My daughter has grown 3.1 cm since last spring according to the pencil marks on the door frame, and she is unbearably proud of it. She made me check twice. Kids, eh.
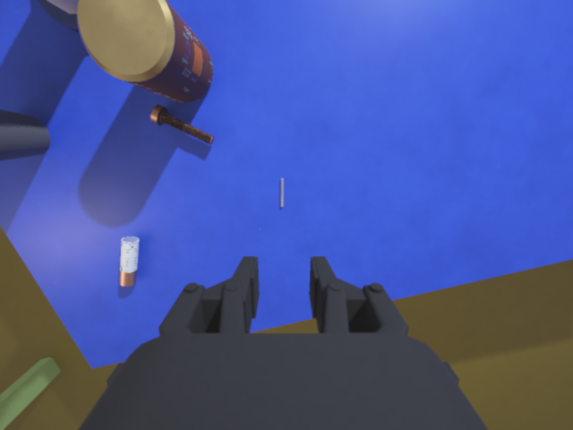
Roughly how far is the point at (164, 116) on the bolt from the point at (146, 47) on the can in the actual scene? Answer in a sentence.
It's about 10.9 cm.

